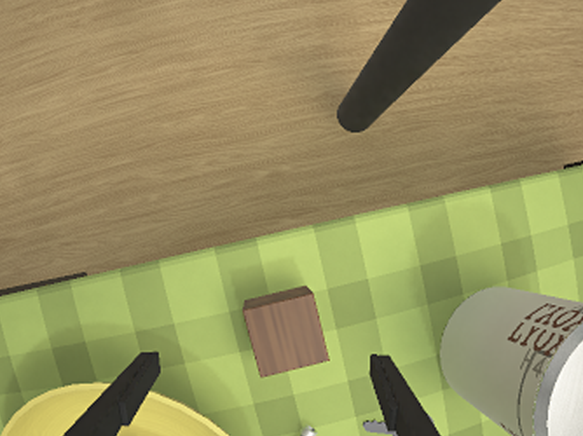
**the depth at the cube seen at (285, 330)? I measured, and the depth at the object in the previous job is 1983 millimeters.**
213 millimeters

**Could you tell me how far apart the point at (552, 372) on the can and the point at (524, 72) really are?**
1239 millimeters

